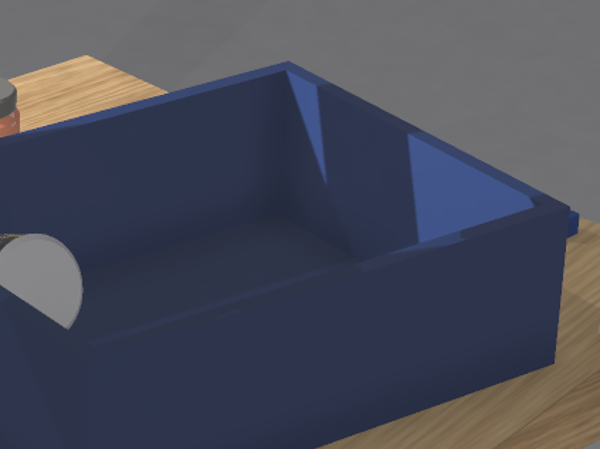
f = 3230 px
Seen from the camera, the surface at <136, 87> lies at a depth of 8.7 ft.
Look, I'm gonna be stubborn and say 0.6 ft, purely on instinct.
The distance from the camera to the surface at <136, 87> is 8.7 ft.
